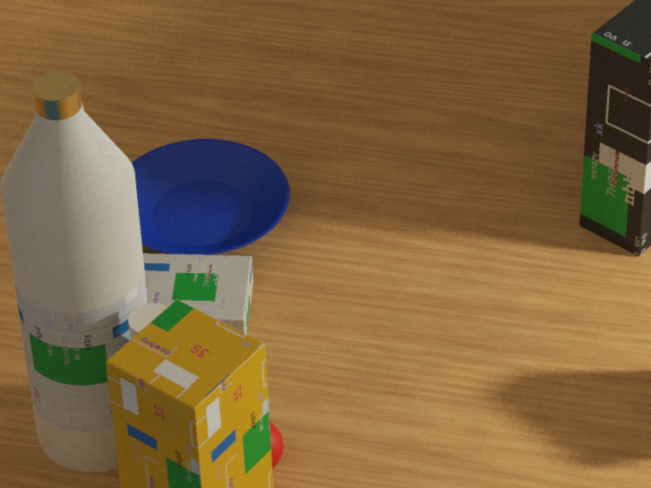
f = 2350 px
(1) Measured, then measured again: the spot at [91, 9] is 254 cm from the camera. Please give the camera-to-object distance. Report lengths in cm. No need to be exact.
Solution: 254
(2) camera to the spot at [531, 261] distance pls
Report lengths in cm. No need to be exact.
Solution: 222
